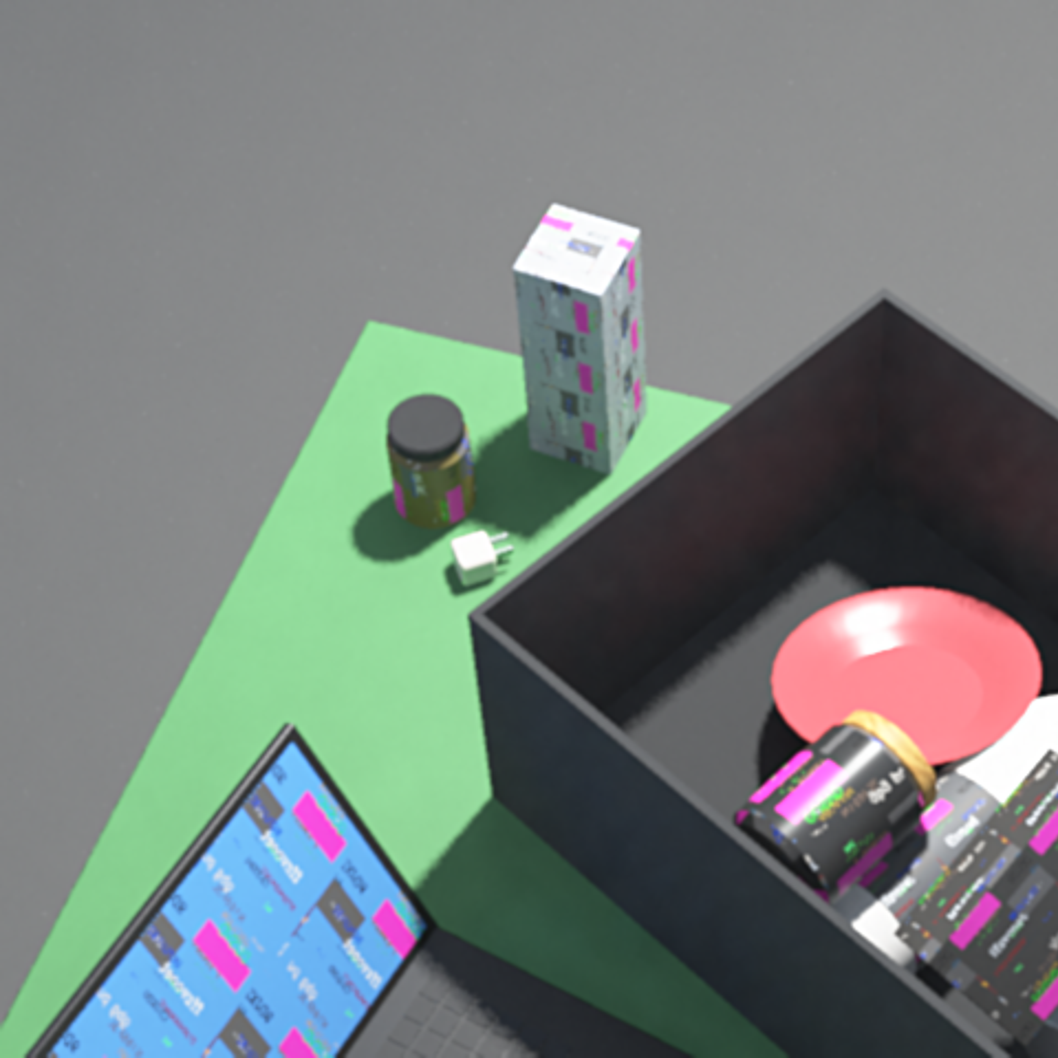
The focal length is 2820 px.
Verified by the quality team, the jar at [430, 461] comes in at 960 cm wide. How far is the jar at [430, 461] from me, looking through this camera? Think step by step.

960 cm can't be right, so I'll go by the picture.
Actual span ≈ 5.9 cm
Opposite edges: (391, 467), (470, 455)
Span in the image = √((470 − 391)² + (467 − 455)²) = 80 px
Depth = focal length × actual span ÷ span in the image = 2820 × 5.9 ÷ 80 = 208.0 cm
